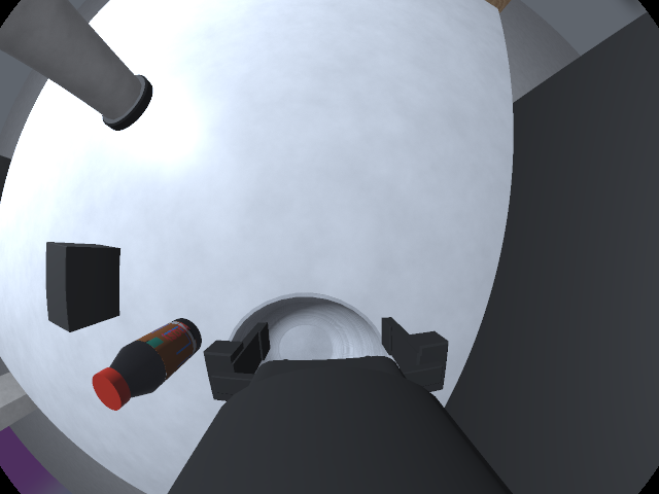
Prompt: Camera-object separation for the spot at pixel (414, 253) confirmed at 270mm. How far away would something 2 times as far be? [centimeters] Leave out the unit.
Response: 54

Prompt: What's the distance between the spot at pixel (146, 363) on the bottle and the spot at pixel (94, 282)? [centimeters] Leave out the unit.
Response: 14.1

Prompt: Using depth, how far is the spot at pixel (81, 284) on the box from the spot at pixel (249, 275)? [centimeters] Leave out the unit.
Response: 19.9

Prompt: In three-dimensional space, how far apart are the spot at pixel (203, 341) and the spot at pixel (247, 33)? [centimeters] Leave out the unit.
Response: 43

